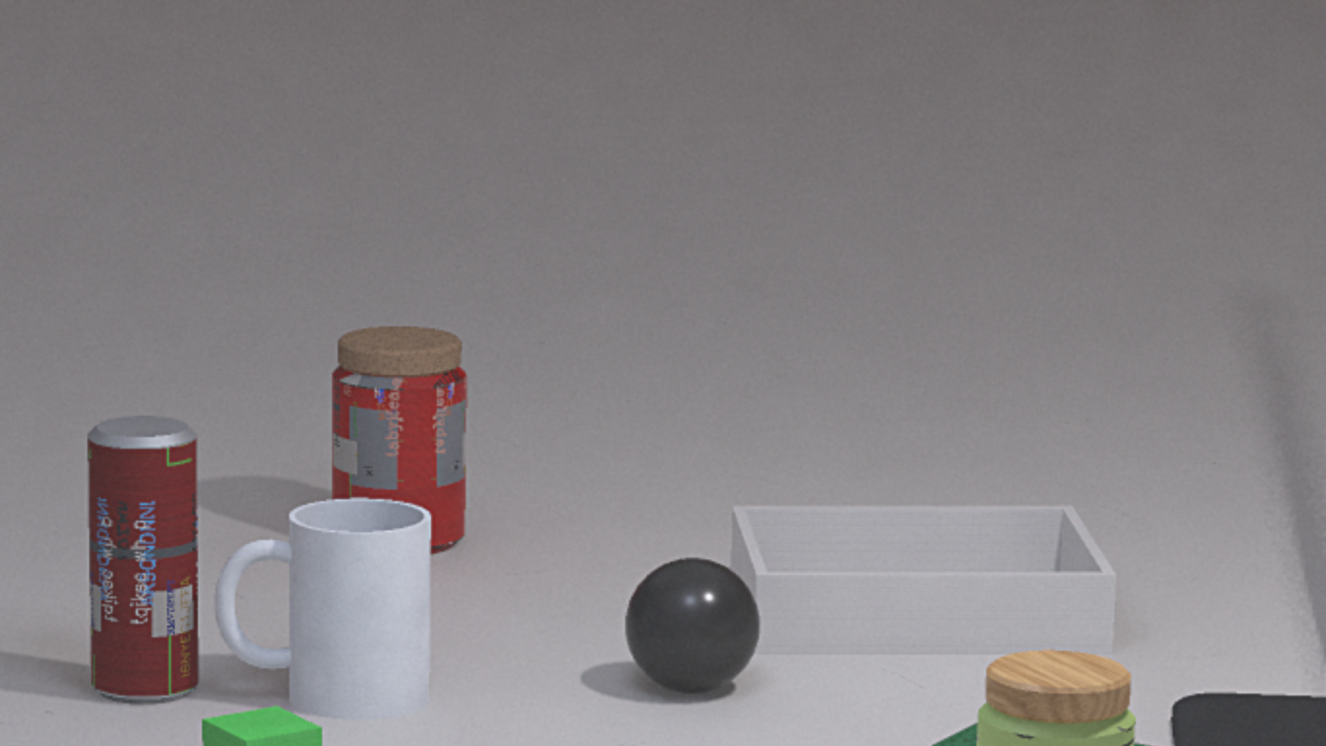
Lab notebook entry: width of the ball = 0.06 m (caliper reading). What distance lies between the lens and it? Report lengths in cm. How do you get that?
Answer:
Real size ~ 6.0 cm (from the question)
Edges: (645, 672), (738, 579)
Size in pixels = sqrt((738 - 645)**2 + (672 - 579)**2) = 132 px
Focal length ~ 4640 px
Depth = focal length * real size / size in pixels = 4640 * 6.0 / 132 = 210.9 cm
